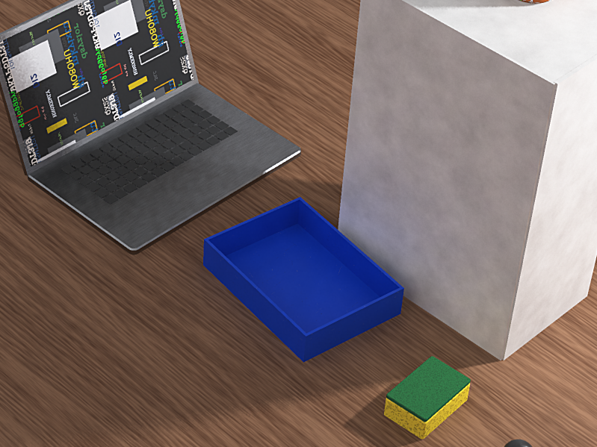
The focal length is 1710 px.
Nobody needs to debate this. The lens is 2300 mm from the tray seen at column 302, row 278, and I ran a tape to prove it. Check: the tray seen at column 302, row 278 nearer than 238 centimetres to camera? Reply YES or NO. YES.
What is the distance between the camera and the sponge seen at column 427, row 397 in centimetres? 210 centimetres.
